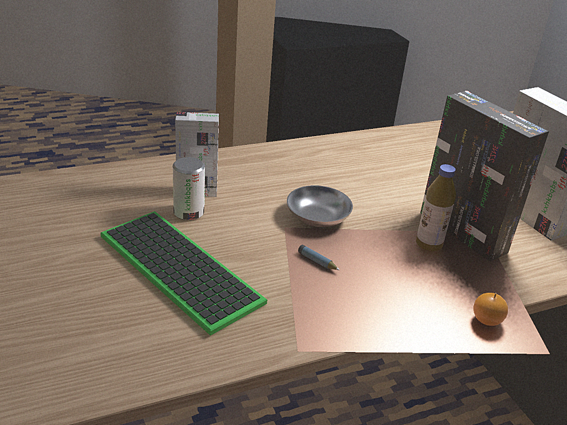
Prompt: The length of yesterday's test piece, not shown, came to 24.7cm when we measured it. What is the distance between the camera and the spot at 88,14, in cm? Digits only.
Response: 380

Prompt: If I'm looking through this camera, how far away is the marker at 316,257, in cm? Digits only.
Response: 130.4

